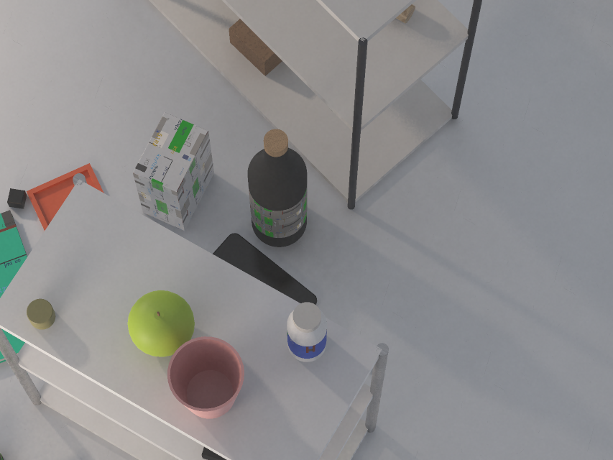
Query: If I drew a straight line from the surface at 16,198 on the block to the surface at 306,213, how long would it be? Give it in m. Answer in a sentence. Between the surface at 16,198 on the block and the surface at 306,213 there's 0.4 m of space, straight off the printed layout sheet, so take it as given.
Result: As the crow flies, the surface at 16,198 on the block to the surface at 306,213 is 0.4 m.
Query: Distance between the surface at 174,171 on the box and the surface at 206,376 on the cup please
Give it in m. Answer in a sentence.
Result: The straight-line distance between the surface at 174,171 on the box and the surface at 206,376 on the cup is 0.4 m.
